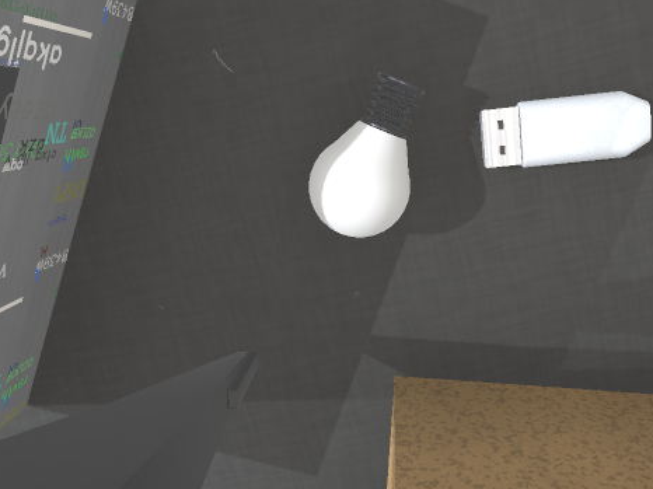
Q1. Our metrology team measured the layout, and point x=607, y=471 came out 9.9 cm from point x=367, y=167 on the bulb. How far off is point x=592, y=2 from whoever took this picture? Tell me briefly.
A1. Depth: 17.3 cm.

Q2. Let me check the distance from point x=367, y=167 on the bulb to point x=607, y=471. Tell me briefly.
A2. I'll go with the given 9.9 cm.

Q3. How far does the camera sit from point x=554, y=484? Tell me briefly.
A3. That's 14.6 cm.

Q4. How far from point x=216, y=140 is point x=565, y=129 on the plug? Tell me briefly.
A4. I get 10.6 cm.

